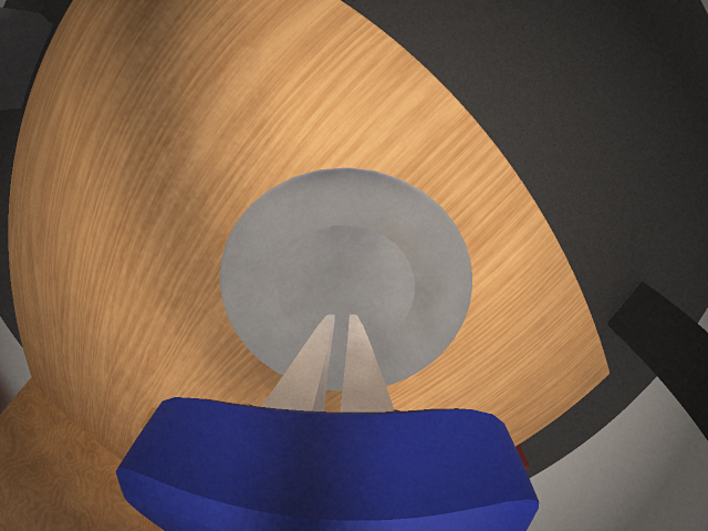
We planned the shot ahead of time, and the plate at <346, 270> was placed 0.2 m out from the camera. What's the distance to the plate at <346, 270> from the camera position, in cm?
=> 20 centimetres
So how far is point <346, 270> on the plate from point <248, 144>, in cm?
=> approx. 11.3 centimetres
